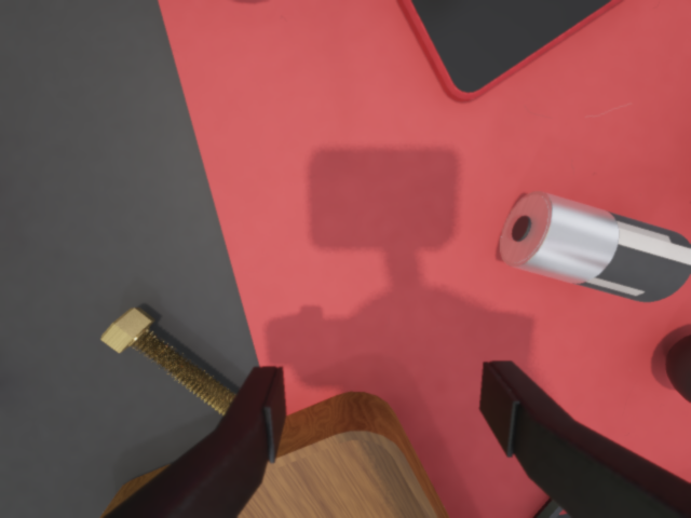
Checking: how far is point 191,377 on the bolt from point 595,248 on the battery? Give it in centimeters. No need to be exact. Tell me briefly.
Point 191,377 on the bolt and point 595,248 on the battery are 19 cm apart.
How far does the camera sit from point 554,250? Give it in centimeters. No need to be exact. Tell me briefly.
The distance between the lens and point 554,250 is 12 cm.
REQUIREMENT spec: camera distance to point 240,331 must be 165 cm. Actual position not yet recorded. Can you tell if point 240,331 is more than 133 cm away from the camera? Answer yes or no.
No.
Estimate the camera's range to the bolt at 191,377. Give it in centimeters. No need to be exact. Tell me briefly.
The z-distance from the camera to the bolt at 191,377 is 16 cm.
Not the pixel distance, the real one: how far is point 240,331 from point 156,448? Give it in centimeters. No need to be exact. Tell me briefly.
Straight-line distance, point 240,331 to point 156,448: 9 cm.
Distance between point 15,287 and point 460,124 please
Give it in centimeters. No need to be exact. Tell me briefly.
A straight line from point 15,287 to point 460,124 would be 23 cm long.
